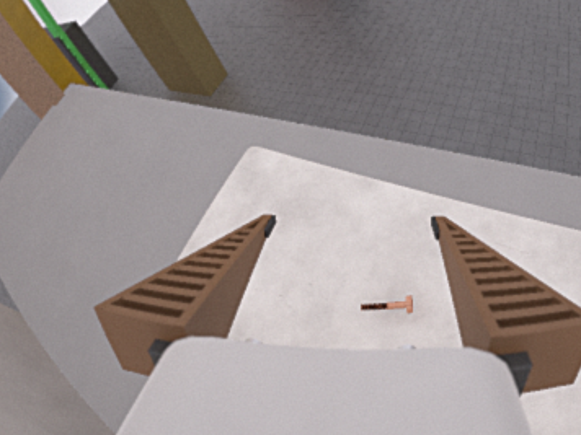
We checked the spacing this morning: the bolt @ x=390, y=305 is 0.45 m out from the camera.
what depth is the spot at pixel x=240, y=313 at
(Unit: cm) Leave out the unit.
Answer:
54.2
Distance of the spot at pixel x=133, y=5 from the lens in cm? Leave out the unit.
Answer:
172.4
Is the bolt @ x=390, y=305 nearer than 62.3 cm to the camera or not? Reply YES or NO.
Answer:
YES
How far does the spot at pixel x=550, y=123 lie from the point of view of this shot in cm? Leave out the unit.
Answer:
129.4
